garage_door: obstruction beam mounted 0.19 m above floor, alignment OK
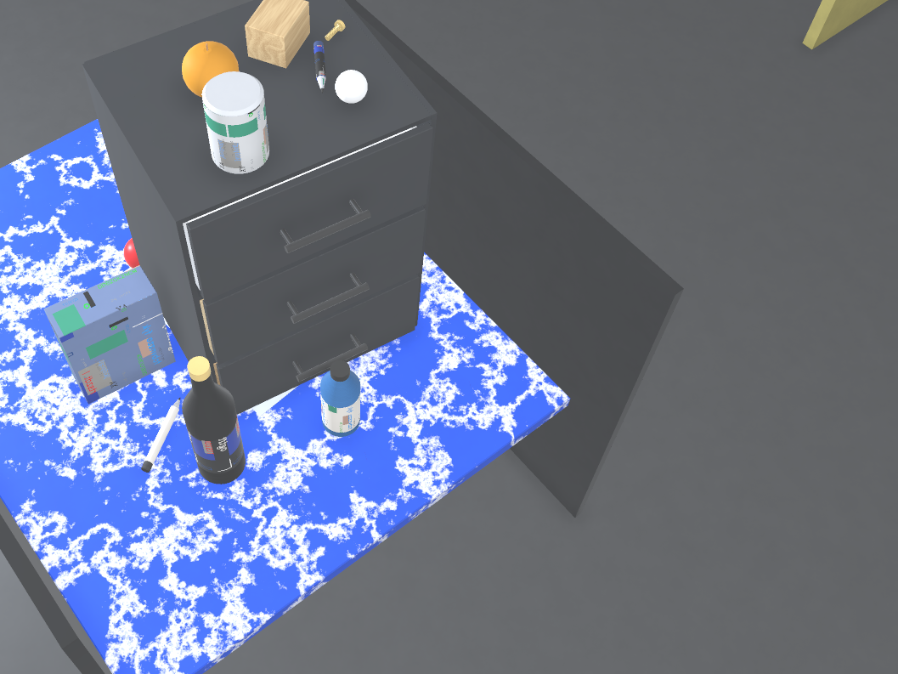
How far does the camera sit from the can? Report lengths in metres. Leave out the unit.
1.26

